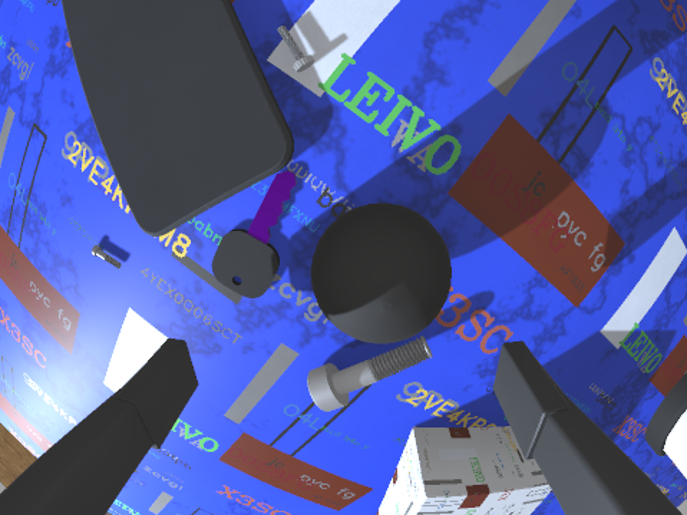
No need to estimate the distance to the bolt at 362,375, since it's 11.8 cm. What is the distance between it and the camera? Using the given value, 11.8 cm.
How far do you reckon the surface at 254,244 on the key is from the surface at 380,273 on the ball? It comes to 5.3 cm.
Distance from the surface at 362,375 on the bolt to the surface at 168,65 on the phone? Straight line: 12.4 cm.
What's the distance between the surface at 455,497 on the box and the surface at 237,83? I get 16.3 cm.
